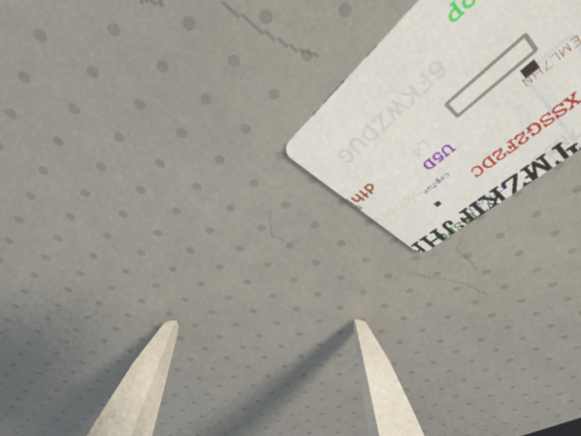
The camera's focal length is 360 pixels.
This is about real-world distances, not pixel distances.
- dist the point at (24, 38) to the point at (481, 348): 17 cm
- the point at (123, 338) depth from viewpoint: 14 cm
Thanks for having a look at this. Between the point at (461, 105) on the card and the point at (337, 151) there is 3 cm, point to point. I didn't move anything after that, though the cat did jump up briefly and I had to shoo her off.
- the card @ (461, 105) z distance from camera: 8 cm
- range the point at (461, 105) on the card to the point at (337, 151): 3 cm
